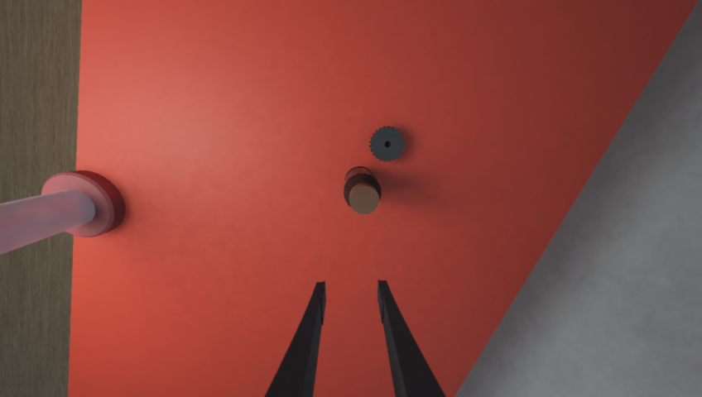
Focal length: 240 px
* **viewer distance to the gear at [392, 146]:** 30.4 cm.
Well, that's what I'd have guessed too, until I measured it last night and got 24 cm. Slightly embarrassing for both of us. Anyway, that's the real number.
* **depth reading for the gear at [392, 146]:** 24 cm.
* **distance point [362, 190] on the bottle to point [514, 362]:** 52.7 cm.
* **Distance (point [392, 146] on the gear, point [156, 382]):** 44.7 cm.
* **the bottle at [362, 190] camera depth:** 18.9 cm.
